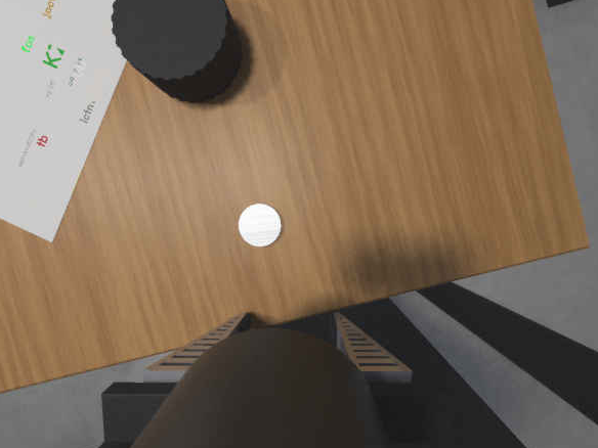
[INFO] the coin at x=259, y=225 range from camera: 14.5 cm
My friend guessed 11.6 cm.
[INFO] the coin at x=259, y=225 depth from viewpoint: 14.5 cm
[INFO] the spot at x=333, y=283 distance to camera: 14.5 cm
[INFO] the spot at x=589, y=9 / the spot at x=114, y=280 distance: 171.7 cm
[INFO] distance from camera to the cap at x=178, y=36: 12.1 cm
